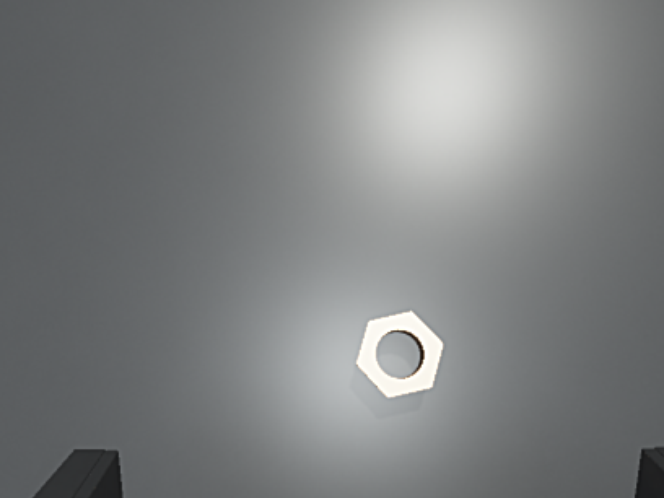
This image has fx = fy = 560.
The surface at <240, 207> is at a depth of 16 centimeters.
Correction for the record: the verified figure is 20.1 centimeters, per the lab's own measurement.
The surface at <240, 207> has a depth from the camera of 20.1 centimeters.
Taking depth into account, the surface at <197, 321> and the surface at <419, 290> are 7.8 centimeters apart.
